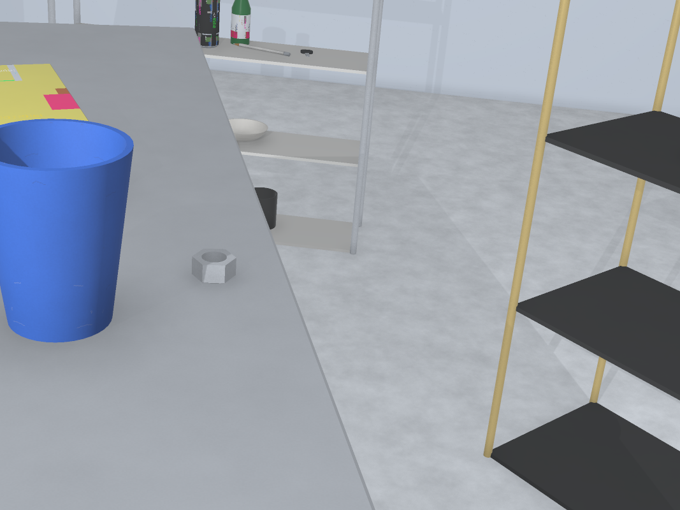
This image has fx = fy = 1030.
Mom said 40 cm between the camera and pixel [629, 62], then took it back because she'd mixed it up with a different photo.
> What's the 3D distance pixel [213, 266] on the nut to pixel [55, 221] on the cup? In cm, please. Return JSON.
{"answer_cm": 10.7}
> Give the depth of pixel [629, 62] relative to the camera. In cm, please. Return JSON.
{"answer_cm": 354.5}
